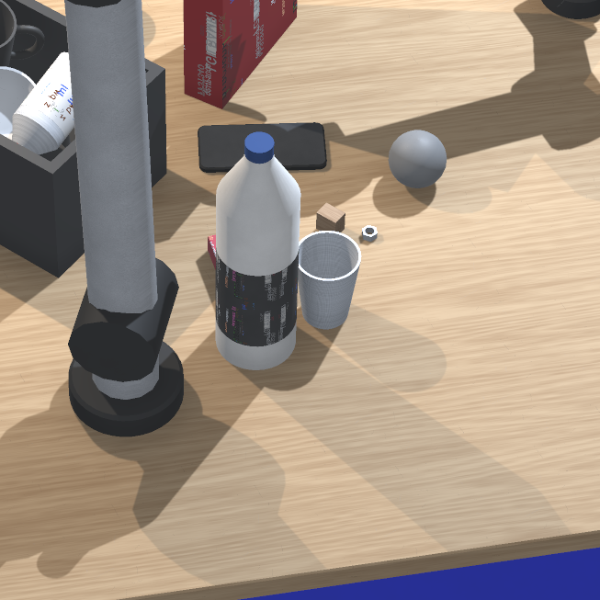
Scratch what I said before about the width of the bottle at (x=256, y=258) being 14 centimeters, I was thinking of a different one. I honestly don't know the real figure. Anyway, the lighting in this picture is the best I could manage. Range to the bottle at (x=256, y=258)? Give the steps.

Real size ~ 8.6 cm
Edge pixels: (216, 250), (298, 250)
Size in the image = 298 - 216 = 82 px
Focal length ~ 2860 px
Distance = focal length * real size / size in the image = 2860 * 8.6 / 82 = 300.0 cm
